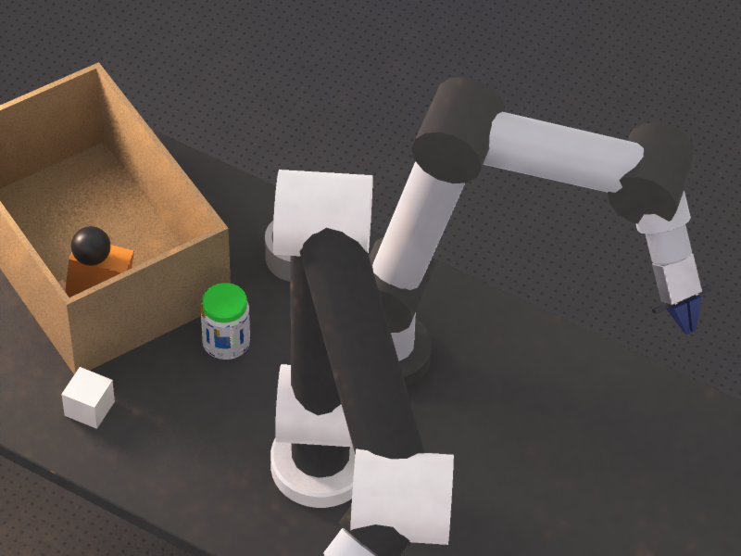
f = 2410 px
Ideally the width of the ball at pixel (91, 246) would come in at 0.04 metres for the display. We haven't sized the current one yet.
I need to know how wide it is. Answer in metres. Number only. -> 0.05
